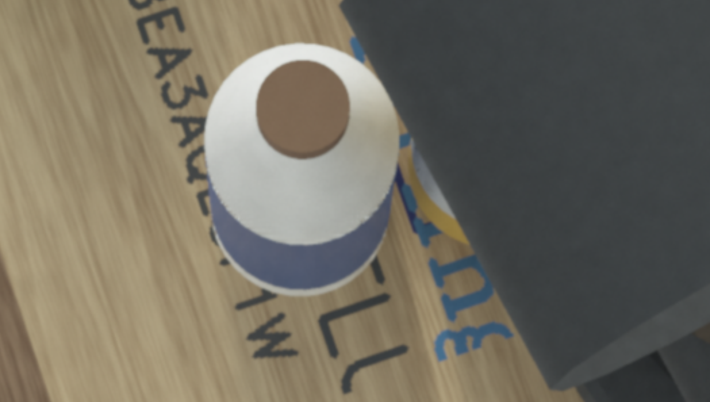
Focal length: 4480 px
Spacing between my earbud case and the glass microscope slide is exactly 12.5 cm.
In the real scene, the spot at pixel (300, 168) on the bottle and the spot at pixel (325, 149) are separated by 2.2 cm, point to point.
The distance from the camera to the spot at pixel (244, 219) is 147.6 cm.
